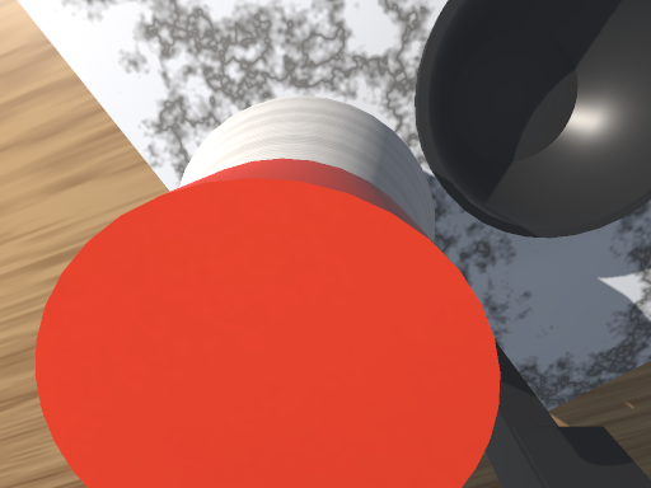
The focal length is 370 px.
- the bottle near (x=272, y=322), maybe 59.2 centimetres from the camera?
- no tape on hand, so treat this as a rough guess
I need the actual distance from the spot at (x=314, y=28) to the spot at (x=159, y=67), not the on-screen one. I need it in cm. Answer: 6 centimetres
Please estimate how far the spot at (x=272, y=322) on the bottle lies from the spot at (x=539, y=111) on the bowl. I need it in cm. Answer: 15.6 centimetres
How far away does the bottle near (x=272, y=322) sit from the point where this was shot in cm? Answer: 2.3 centimetres
